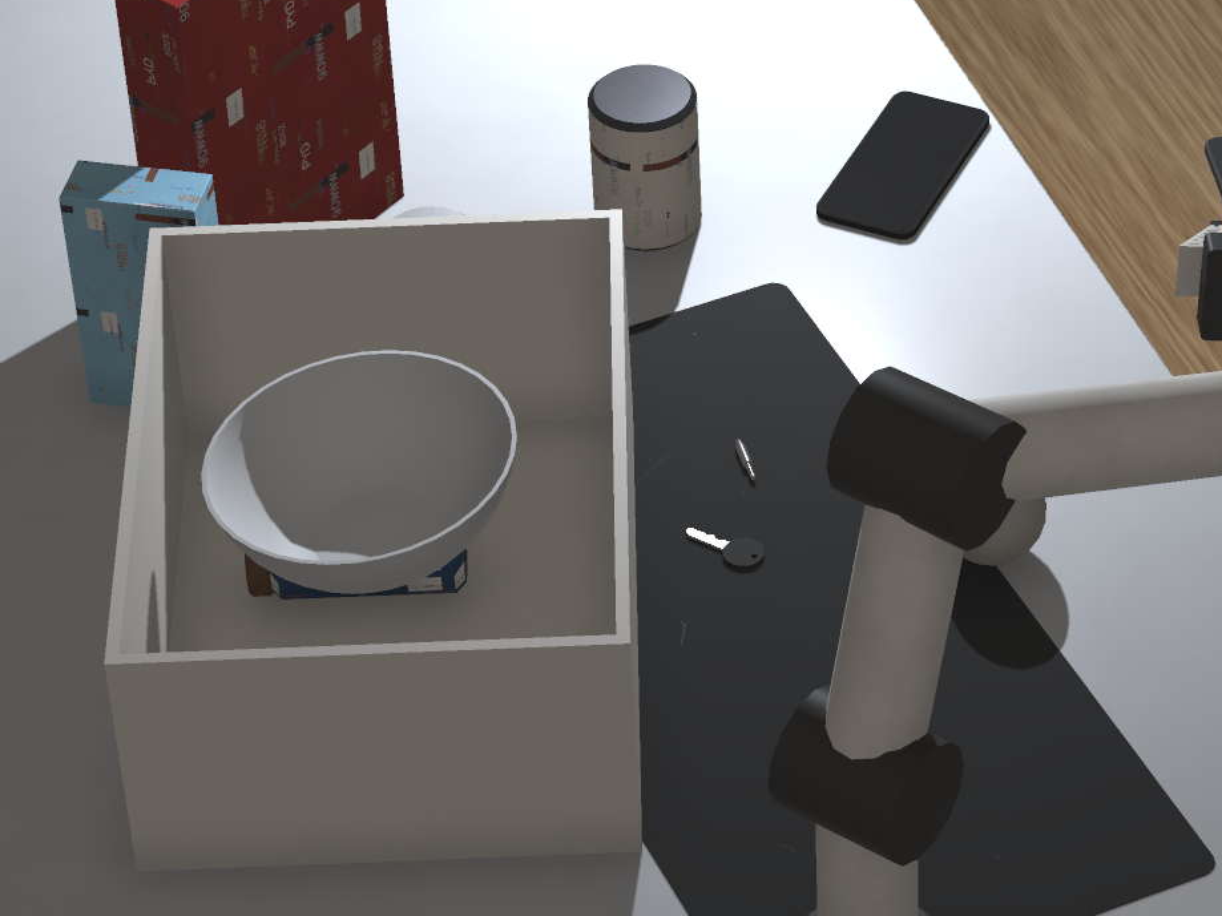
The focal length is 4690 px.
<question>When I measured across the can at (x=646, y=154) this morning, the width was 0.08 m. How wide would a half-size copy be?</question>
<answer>0.04 m</answer>
